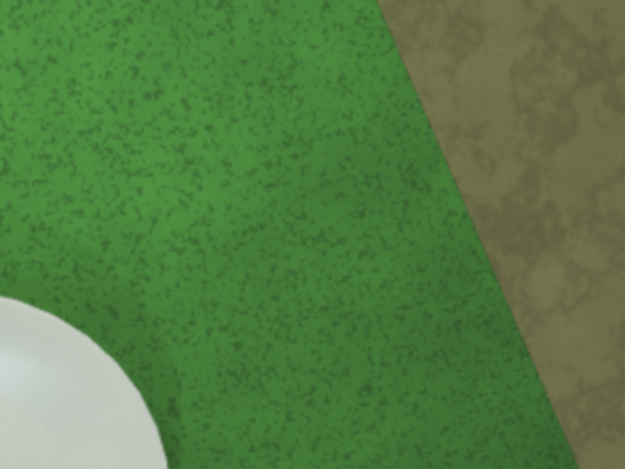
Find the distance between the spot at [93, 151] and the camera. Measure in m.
0.375 metres.

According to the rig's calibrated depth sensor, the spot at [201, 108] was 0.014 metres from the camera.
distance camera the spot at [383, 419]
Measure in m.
0.44 metres.

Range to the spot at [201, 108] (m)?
About 0.398 metres, going by the photo. Is 0.014 metres a typo?

